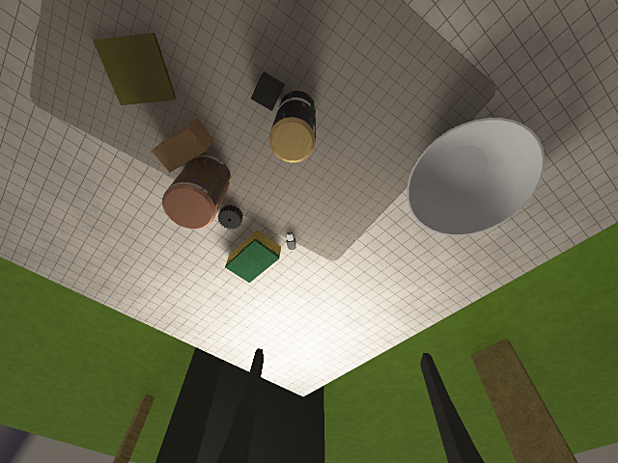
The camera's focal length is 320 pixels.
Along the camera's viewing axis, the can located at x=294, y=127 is 35.2 centimeters out.
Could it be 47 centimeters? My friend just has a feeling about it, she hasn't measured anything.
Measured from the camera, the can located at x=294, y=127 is 35.2 centimeters away.
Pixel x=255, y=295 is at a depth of 70.8 centimeters.
